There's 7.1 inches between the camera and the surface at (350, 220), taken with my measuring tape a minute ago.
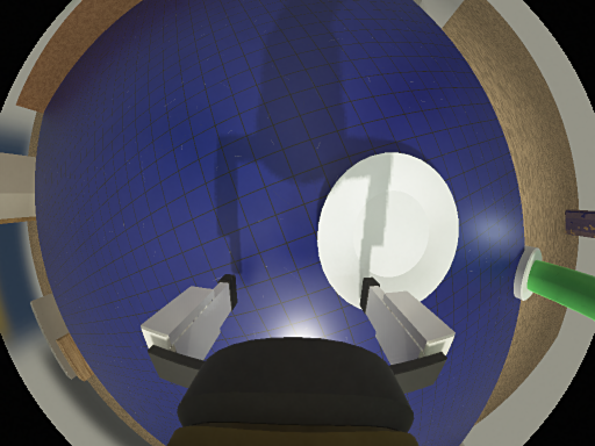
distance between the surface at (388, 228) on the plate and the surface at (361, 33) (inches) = 10.5
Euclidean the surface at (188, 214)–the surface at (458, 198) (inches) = 12.4
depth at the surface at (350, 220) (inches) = 7.1
